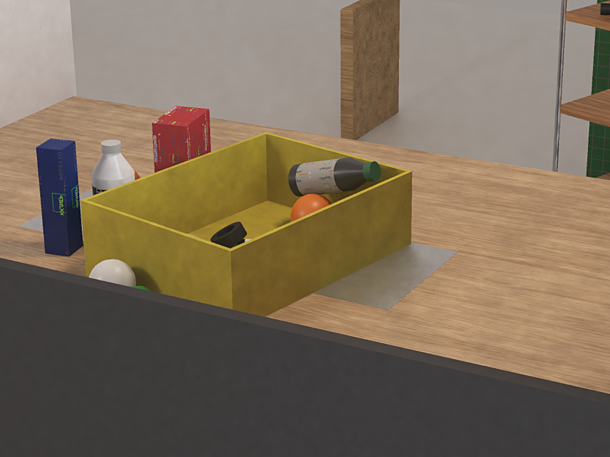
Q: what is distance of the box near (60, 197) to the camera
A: 221 cm
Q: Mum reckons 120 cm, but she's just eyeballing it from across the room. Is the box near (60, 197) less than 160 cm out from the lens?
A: nope
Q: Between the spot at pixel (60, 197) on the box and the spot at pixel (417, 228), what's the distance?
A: 56 cm
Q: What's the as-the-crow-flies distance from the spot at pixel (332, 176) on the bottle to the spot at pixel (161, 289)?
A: 34 cm
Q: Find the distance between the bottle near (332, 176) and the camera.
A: 224 cm
